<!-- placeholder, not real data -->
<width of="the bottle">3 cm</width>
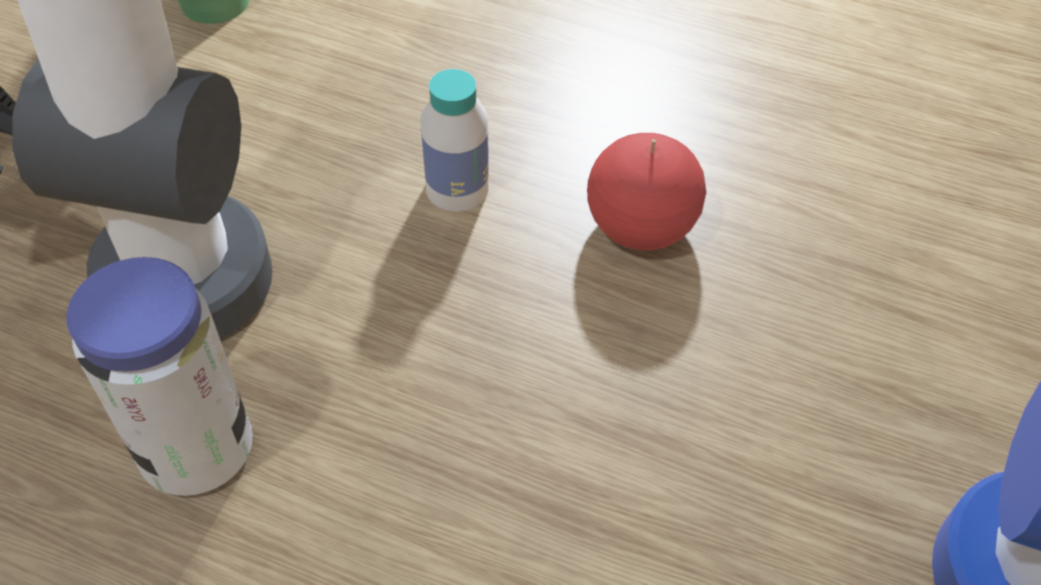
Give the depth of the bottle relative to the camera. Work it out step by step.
True size ~ 4.3 cm
Opposite edges: (422, 141), (488, 138)
Size in pixels = sqrt((488 - 422)**2 + (141 - 138)**2) = 66 px
Focal length ~ 1090 px
Depth = focal length * true size / size in pixels = 1090 * 4.3 / 66 = 71.0 cm
